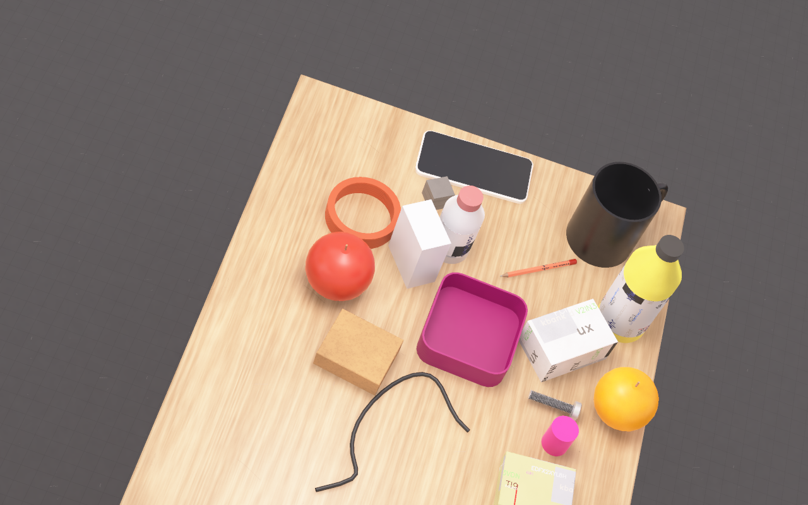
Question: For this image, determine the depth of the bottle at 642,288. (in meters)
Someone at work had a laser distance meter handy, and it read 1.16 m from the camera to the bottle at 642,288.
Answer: 1.16 m

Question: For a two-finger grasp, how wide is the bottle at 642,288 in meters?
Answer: 0.05 m

